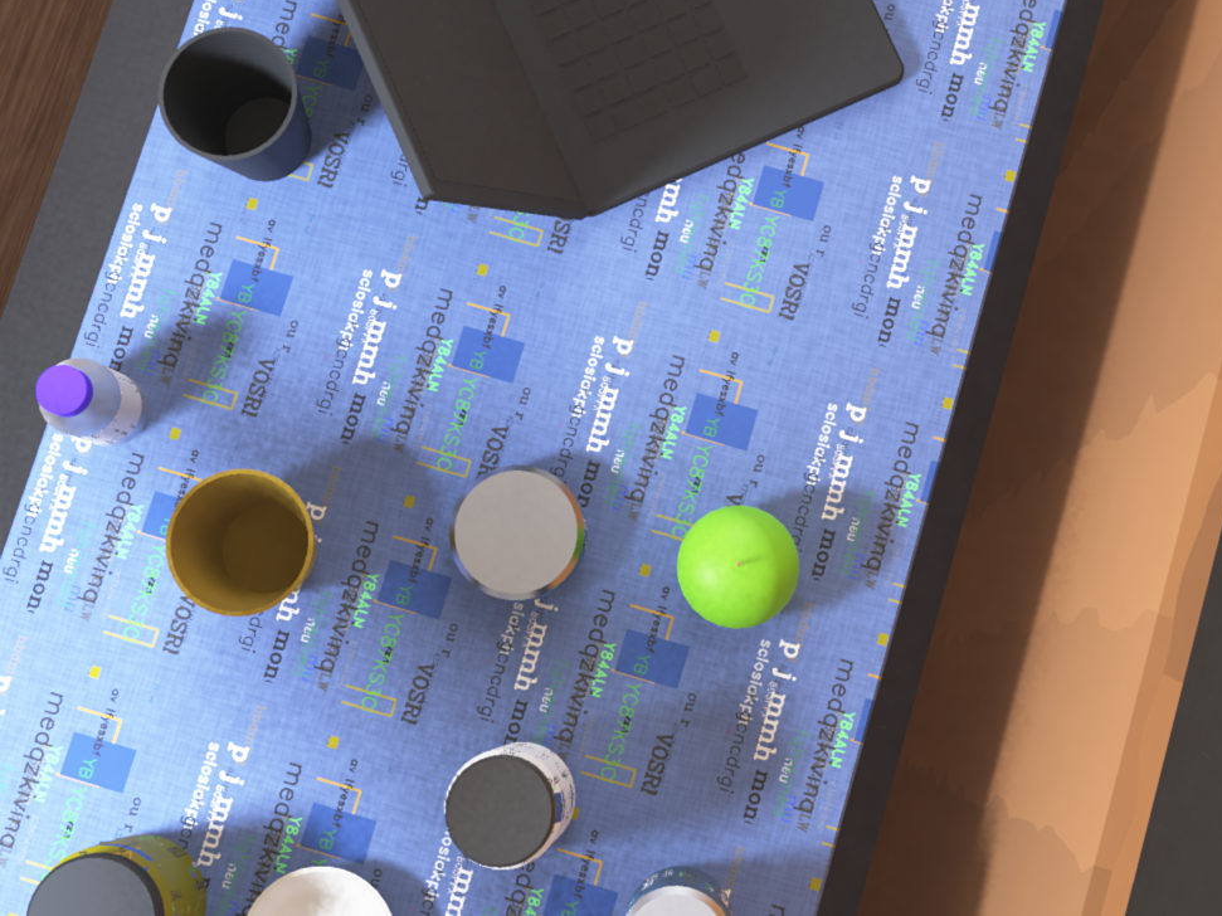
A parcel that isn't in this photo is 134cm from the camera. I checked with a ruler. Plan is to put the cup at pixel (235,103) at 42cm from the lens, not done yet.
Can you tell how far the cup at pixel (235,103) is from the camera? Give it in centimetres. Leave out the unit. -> 131.8
